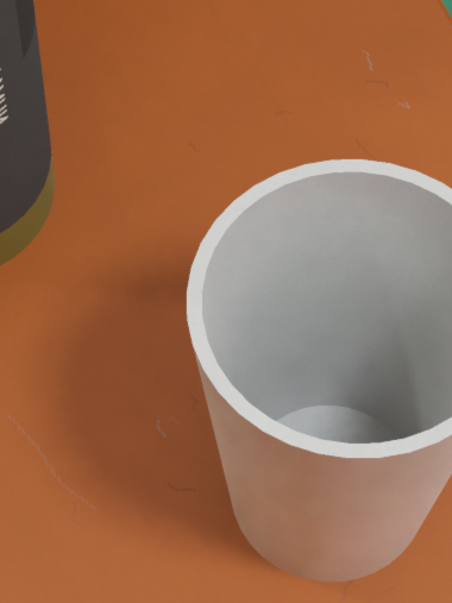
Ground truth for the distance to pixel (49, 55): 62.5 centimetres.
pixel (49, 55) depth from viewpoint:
62.5 centimetres
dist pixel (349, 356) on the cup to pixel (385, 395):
1.7 centimetres
